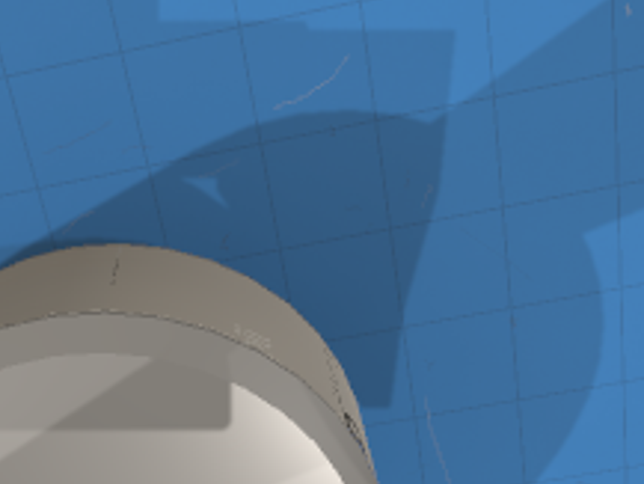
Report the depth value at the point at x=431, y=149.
16.8 centimetres.
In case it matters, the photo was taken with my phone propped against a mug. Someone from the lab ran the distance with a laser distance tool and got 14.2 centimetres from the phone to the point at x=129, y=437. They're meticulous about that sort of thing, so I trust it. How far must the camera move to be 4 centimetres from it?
10.2 centimetres.
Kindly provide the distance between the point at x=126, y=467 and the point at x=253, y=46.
6.6 centimetres.
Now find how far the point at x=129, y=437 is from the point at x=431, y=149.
6.6 centimetres.
